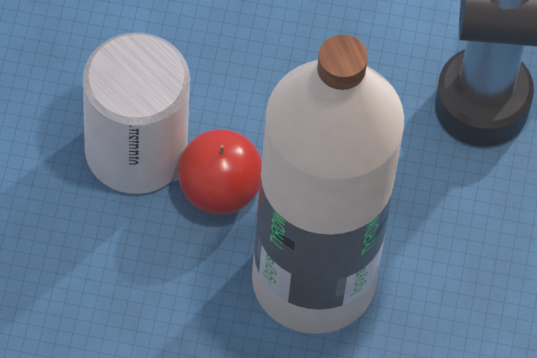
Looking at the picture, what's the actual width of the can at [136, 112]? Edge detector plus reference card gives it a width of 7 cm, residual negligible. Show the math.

Physical size = 7.0 cm, as given
There's nothing to calculate: the width is 7.0 cm.
